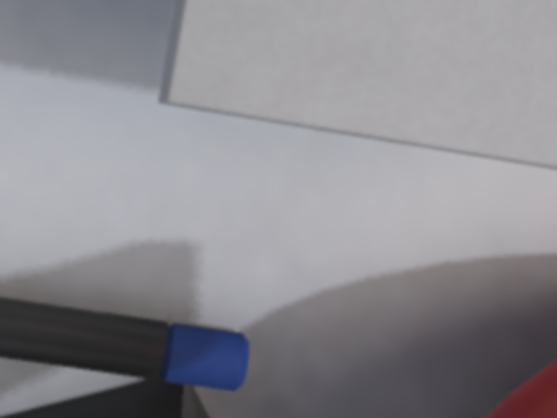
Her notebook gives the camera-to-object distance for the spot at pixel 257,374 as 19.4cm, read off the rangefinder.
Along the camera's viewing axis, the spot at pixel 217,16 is 10.1cm out.
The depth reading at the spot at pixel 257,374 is 19.4cm.
